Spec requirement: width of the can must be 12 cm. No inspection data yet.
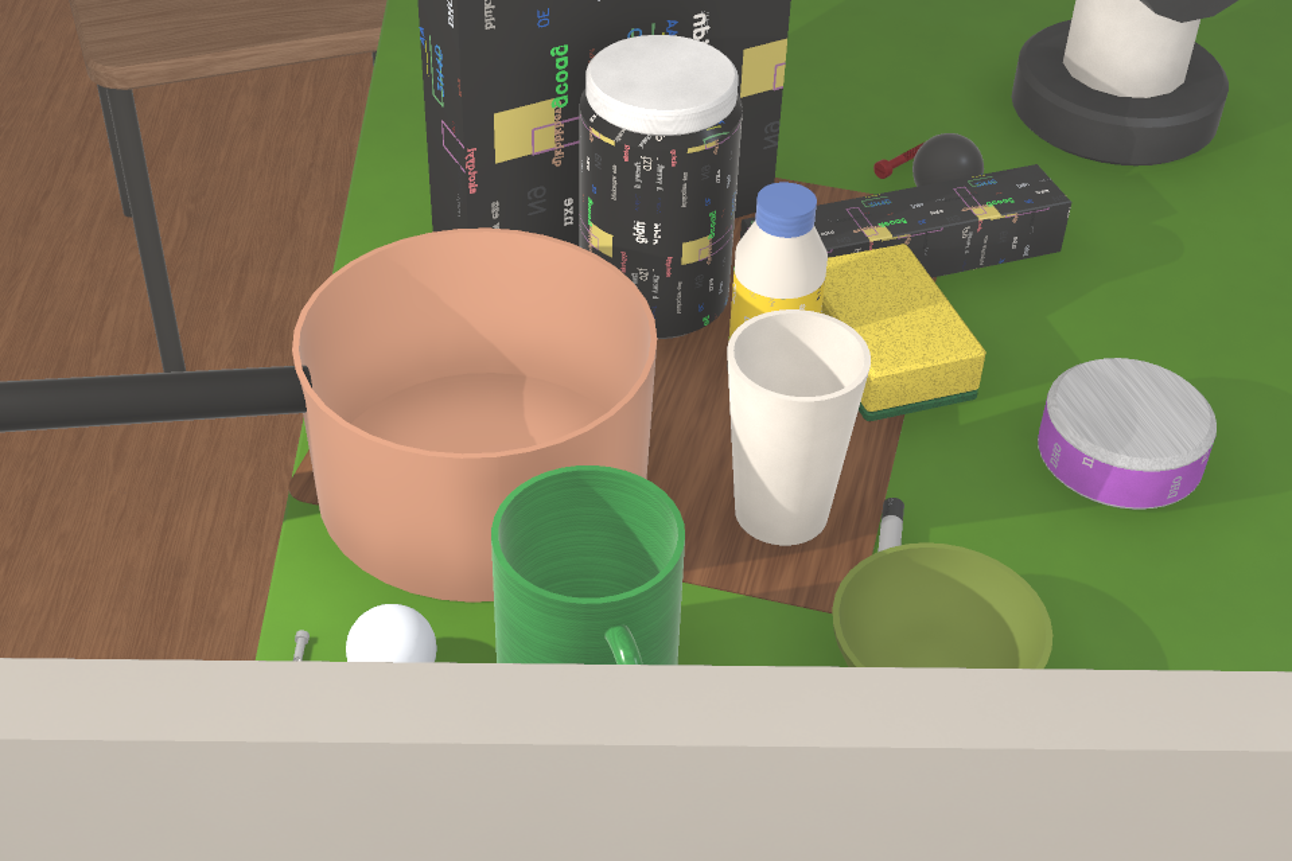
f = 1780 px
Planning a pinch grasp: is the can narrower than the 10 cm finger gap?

Yep

